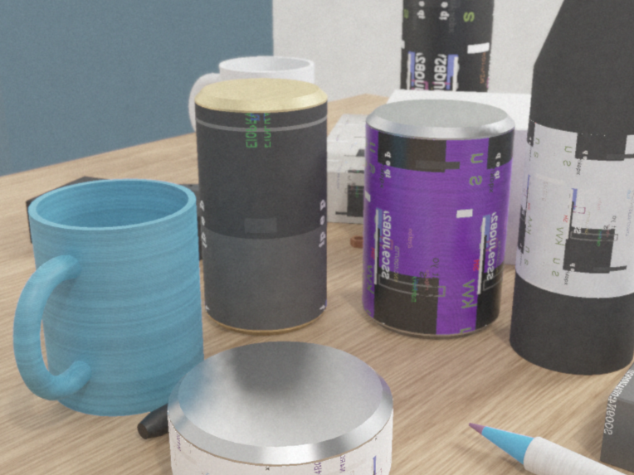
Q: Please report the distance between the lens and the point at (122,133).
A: 2162 millimeters
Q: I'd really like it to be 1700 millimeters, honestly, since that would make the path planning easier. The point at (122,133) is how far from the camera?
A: 2162 millimeters
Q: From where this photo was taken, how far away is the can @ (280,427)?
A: 301 millimeters
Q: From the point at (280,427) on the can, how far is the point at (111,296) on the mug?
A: 97 millimeters
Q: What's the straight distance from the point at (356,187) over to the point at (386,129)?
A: 182 millimeters
